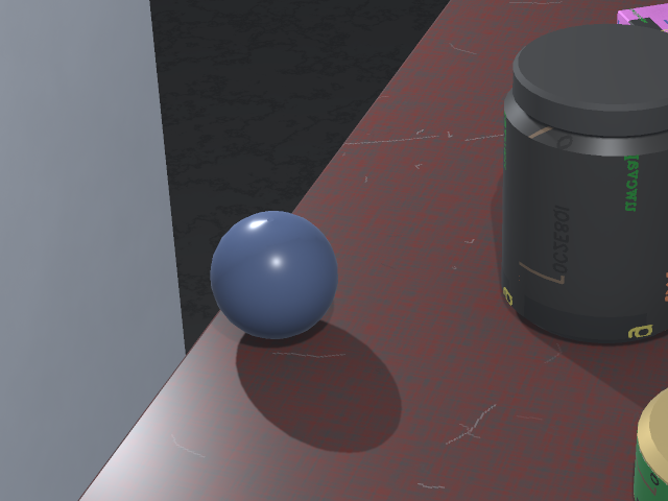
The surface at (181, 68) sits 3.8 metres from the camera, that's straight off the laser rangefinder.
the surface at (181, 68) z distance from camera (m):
3.8
